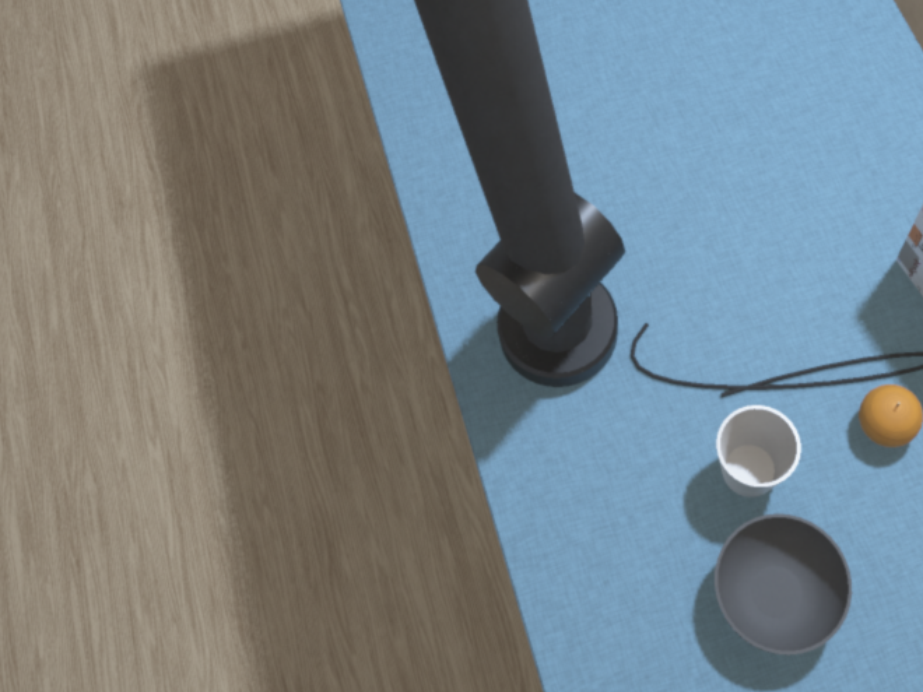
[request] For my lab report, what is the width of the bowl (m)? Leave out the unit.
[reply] 0.122
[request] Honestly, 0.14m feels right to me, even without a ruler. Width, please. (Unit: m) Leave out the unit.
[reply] 0.122
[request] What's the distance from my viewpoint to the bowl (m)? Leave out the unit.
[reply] 1.081
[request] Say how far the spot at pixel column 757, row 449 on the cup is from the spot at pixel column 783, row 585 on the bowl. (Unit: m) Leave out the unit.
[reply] 0.131
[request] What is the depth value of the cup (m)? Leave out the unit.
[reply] 1.142
